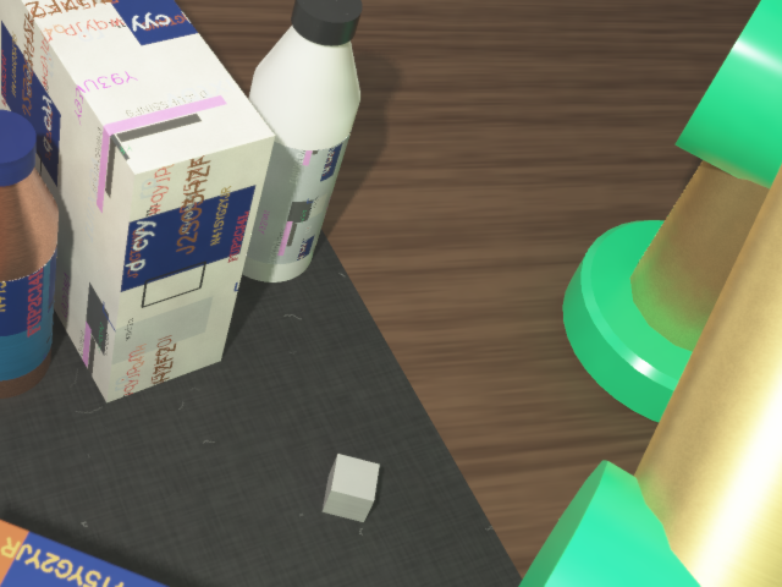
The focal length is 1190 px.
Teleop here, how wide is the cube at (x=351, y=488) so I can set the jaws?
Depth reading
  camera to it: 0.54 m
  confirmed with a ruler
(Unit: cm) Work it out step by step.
Depth = 54.0 cm (from the question)
Edges: (327, 482), (374, 494)
Apparent size = sqrt((374 - 327)^2 + (494 - 482)^2) = 49 px
True size = depth * apparent size / focal length = 54.0 * 49 / 1190 = 2.2 cm
